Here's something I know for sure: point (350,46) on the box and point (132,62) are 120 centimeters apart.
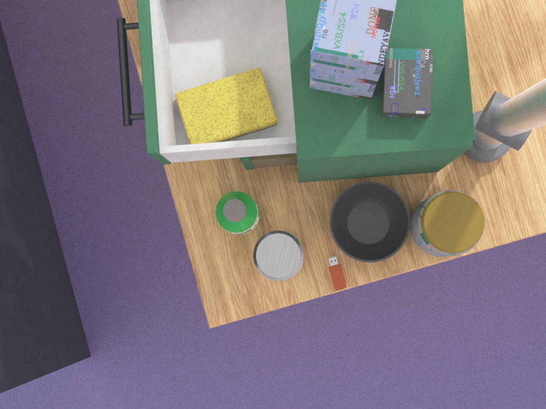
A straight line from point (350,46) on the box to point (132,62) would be 120 centimeters long.
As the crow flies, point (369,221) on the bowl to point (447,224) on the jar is 13.6 centimeters.
